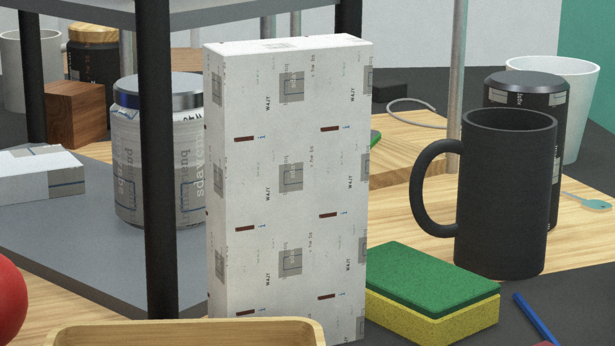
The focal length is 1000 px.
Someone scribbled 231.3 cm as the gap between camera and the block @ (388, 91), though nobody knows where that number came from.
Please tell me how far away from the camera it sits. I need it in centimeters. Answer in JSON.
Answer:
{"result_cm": 119.9}
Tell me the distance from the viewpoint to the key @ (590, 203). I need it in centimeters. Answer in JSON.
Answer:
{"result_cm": 85.6}
